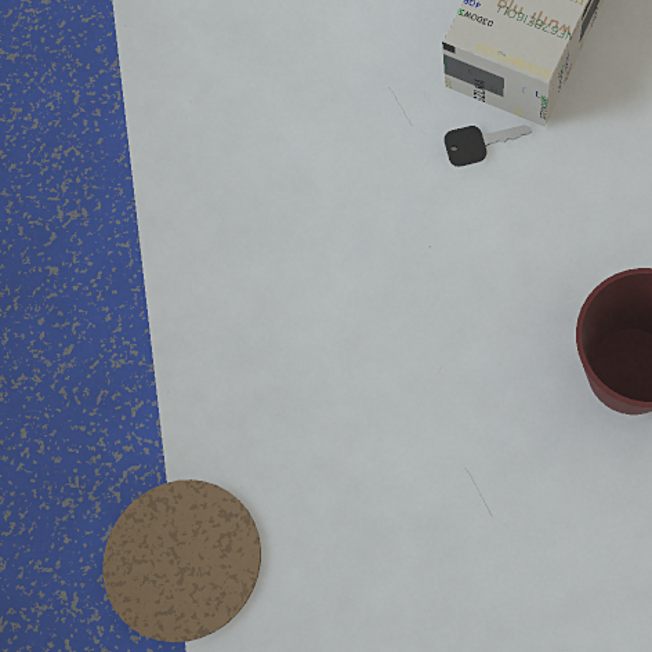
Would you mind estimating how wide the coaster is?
Around 85 mm
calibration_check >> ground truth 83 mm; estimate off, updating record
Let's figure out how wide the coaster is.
83 mm
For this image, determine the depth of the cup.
Around 714 mm
